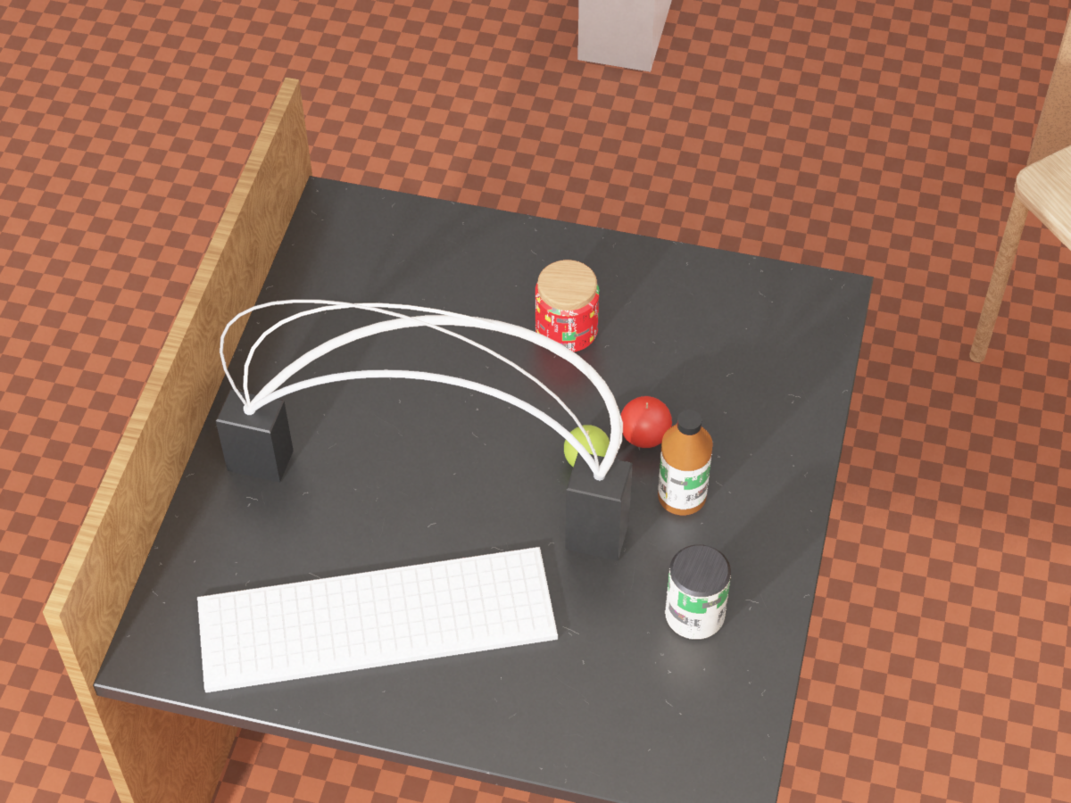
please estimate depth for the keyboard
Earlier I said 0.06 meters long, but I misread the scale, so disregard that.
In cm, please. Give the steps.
Real span ≈ 43.3 cm
Endpoints: (201, 644), (548, 592)
Span in pixels = √((548 − 201)² + (644 − 592)²) = 351 px
Focal length ≈ 1950 px
Distance from the camera = focal length × real span / span in pixels = 1950 × 43.3 / 351 = 240.6 cm
